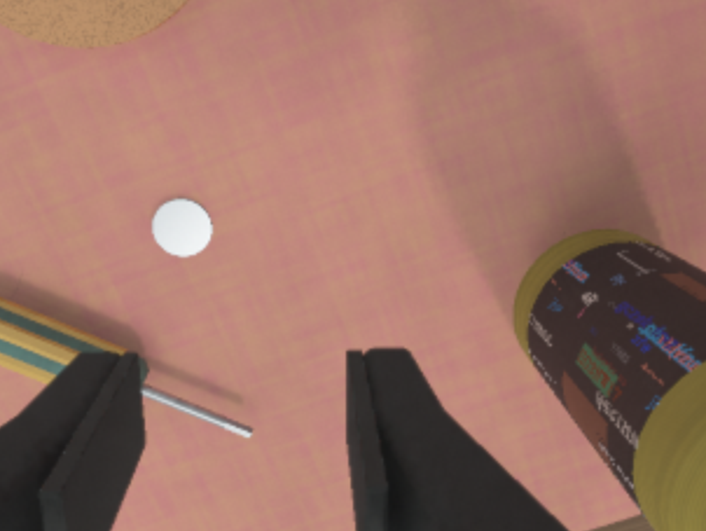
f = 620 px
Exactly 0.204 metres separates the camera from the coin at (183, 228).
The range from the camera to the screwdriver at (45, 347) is 0.197 metres.
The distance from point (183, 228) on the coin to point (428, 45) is 0.099 metres.
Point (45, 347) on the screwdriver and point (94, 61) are 0.092 metres apart.
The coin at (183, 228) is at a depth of 0.204 metres.
